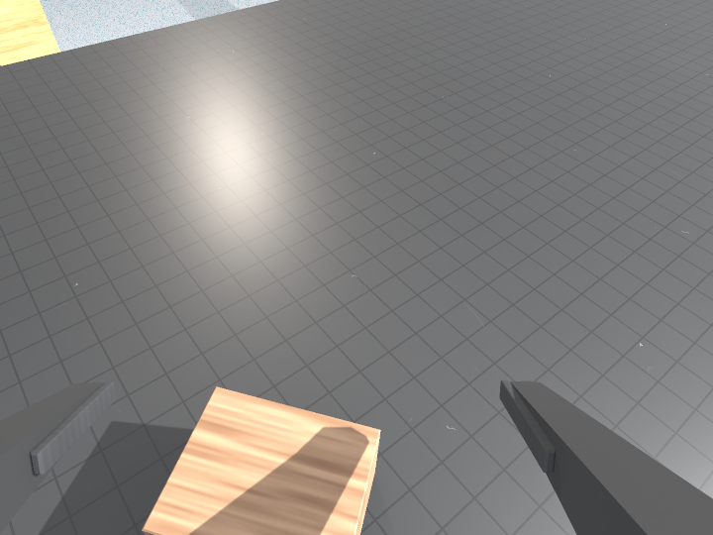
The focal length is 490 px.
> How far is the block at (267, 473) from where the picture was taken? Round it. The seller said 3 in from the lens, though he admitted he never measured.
5 in
